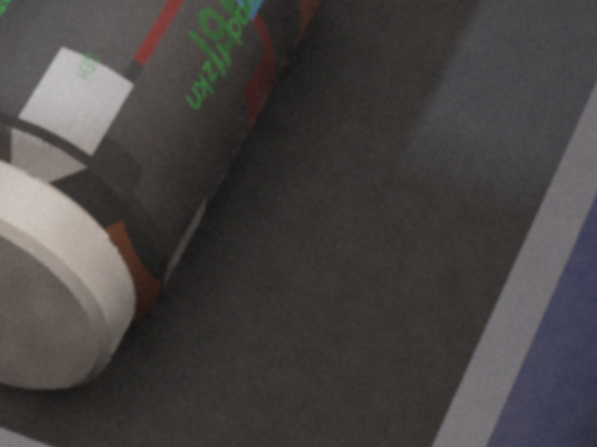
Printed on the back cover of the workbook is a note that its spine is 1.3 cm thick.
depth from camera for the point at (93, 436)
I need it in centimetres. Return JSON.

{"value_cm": 50.2}

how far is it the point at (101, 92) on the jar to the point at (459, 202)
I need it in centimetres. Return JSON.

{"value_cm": 9.7}

